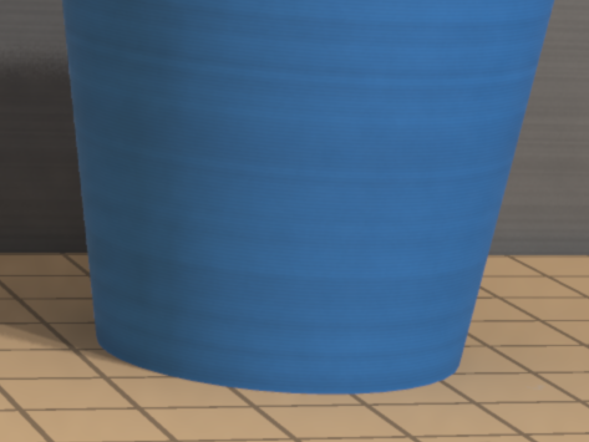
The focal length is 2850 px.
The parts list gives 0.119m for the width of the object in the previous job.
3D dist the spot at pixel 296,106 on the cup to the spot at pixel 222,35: 0.016m
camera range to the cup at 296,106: 0.428m
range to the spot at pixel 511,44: 0.442m
